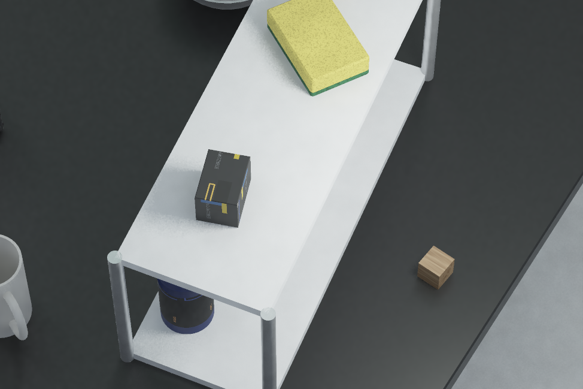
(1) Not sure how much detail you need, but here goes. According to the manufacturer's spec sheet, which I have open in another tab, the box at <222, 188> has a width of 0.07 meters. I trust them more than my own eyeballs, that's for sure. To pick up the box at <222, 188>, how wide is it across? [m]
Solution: 0.07 meters
